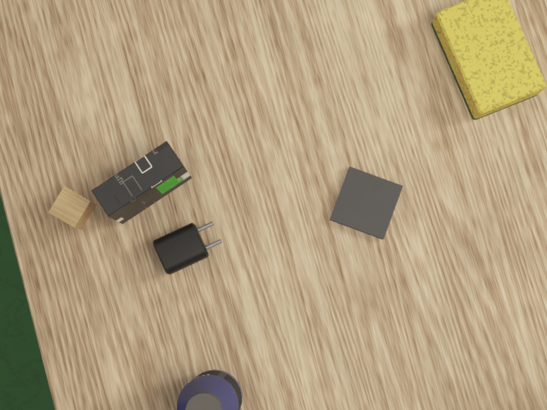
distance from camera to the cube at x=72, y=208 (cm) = 87.5
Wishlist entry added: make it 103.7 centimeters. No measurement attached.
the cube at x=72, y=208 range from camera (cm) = 87.5
